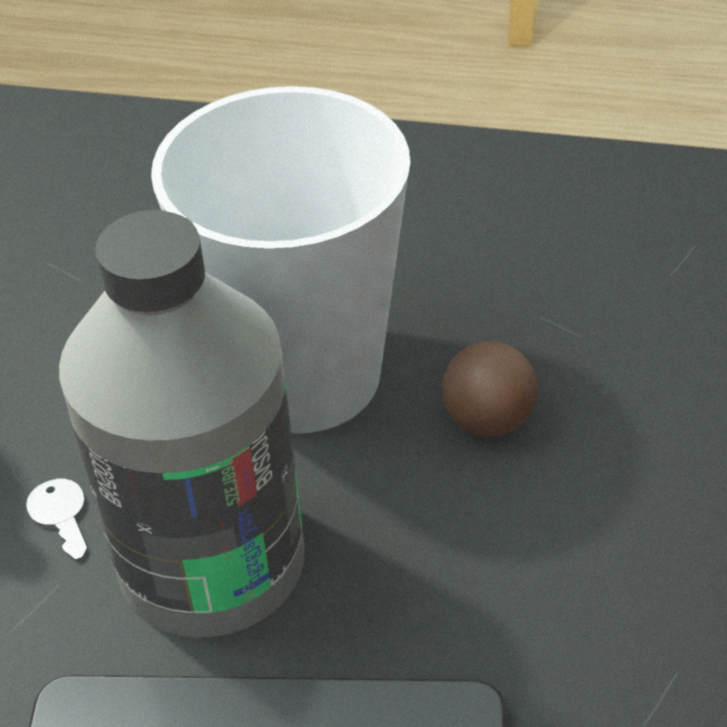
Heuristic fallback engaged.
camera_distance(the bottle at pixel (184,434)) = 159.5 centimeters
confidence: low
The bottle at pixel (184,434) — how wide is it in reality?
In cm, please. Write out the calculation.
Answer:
Distance ≈ 42.6 cm
Endpoints: (80, 451), (286, 393)
Size in the image = √((286 − 80)² + (451 − 393)²) = 214 px
Focal length ≈ 1370 px
Physical size = distance × size in the image / focal length = 42.6 × 214 / 1370 = 6.7 cm
